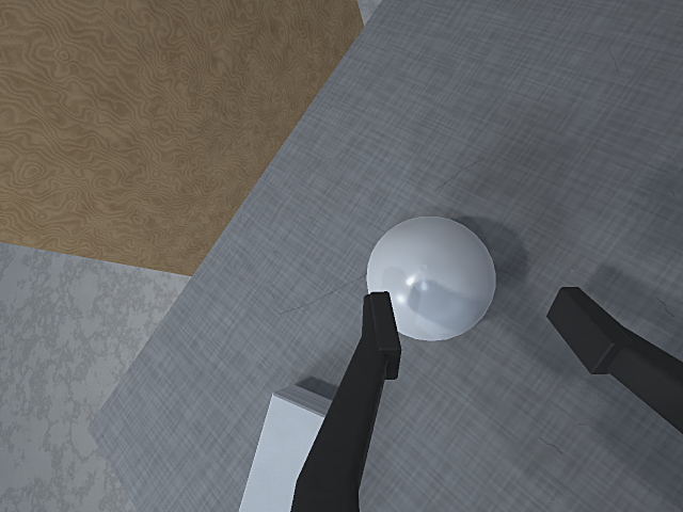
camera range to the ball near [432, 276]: 0.137 m
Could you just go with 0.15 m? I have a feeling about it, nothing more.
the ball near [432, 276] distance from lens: 0.137 m
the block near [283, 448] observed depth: 0.18 m
